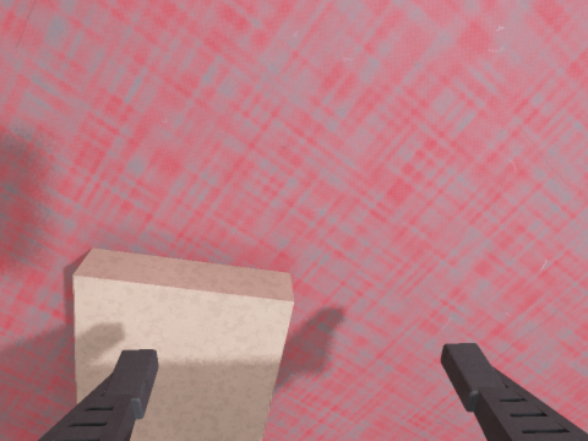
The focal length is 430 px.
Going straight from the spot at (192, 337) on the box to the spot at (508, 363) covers 15.7 centimeters.
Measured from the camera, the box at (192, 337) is 16.7 centimeters away.
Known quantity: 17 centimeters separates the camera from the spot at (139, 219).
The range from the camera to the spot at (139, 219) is 17 centimeters.
